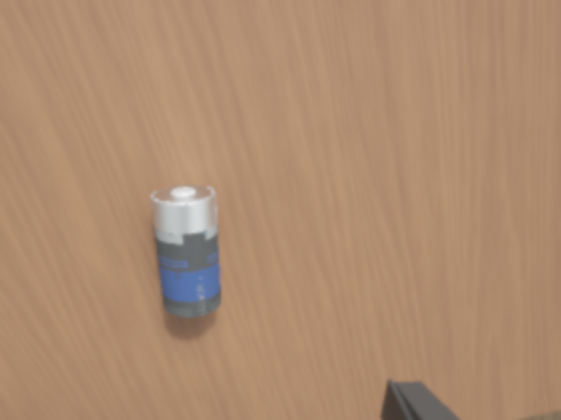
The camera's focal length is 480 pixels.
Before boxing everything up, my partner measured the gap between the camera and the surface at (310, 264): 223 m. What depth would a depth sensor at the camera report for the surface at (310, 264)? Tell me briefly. I think there's been a mix-up: it looks like 223 millimetres, not 223 m.
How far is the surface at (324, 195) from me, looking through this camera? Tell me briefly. Somewhere near 214 millimetres.
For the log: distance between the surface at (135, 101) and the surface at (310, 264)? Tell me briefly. Around 102 millimetres.
